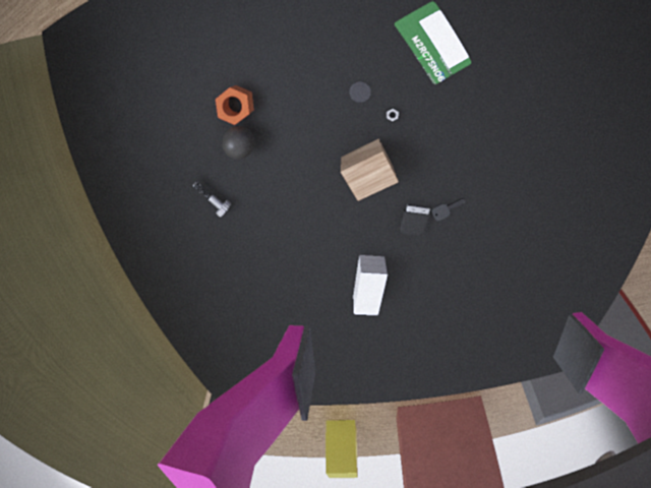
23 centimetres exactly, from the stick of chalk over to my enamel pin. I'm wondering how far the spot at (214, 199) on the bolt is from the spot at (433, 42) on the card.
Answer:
33.5 centimetres
